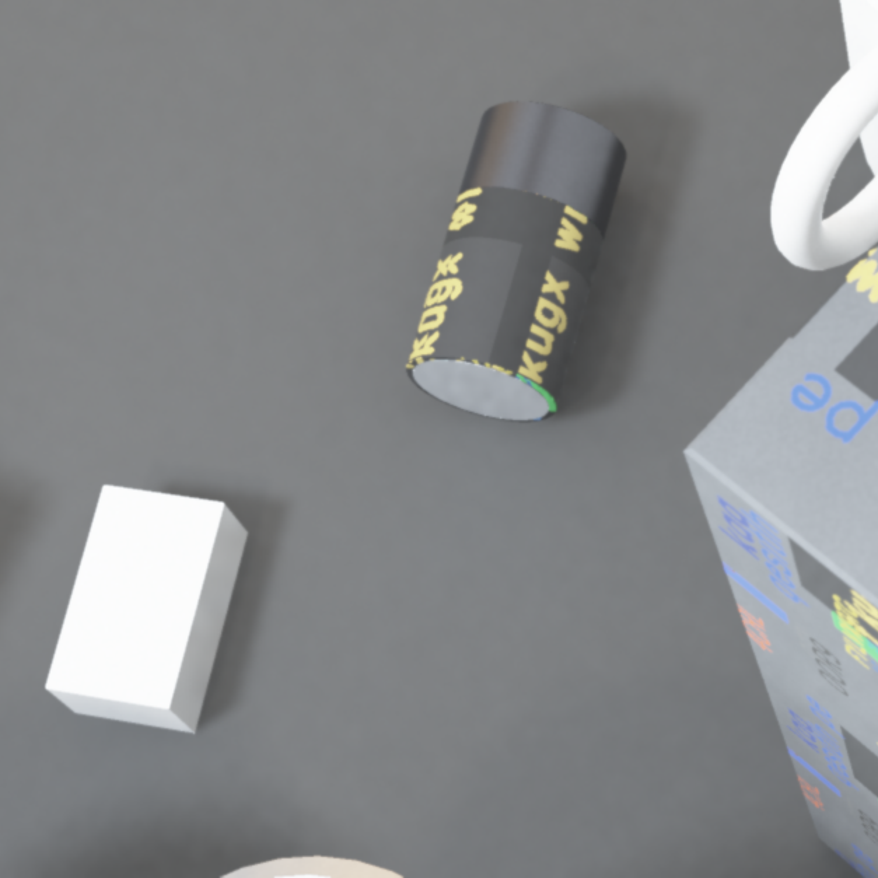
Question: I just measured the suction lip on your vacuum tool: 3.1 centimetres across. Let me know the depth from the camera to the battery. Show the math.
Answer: True span: about 3.2 cm
Opposite edges: (445, 239), (592, 282)
Span in the image = sqrt((592 - 445)^2 + (282 - 239)^2) = 153 px
Focal length: about 2700 px
Distance from the camera = focal length * true span / span in the image = 2700 * 3.2 / 153 = 56.5 cm
